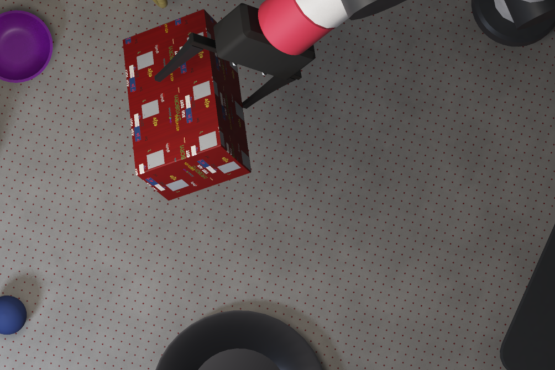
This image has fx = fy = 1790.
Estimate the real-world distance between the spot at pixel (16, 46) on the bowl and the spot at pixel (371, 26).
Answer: About 0.39 metres.
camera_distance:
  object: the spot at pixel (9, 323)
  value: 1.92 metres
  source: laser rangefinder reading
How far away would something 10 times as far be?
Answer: That would be 19.2 metres.
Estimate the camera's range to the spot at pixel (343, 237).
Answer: It's 1.97 metres away.
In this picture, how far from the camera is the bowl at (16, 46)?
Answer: It's 1.98 metres away.
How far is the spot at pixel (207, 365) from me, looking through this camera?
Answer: Depth: 1.96 metres.
